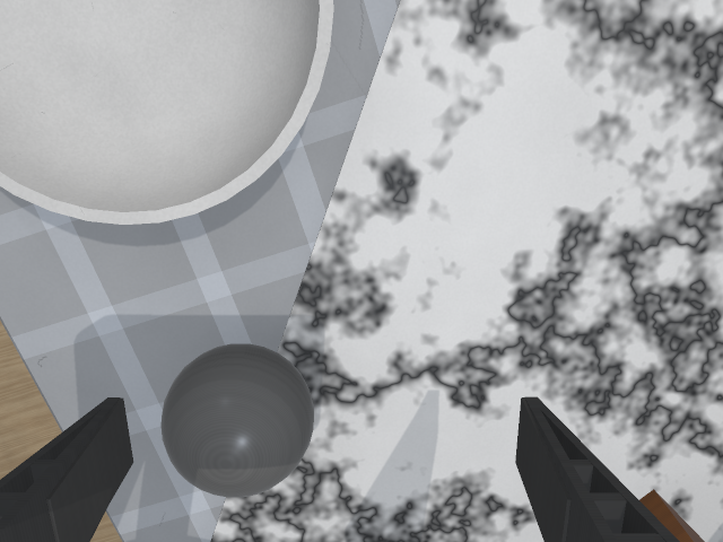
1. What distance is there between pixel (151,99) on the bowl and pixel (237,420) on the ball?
8.2 cm.
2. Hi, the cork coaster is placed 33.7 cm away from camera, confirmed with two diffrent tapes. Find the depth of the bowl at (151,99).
15.2 cm.
